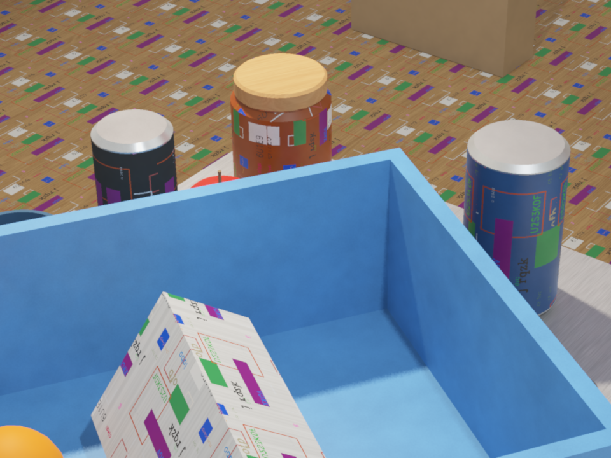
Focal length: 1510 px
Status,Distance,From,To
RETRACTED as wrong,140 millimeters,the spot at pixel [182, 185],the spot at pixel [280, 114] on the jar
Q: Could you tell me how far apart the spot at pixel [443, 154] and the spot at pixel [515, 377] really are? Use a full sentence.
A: Measured in 3D, the distance from the spot at pixel [443, 154] to the spot at pixel [515, 377] is 2160 millimeters.
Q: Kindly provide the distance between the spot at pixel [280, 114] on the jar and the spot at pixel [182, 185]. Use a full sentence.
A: Between the spot at pixel [280, 114] on the jar and the spot at pixel [182, 185], the distance is 114 millimeters.
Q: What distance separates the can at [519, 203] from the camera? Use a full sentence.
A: Measured from the camera, the can at [519, 203] is 957 millimeters away.
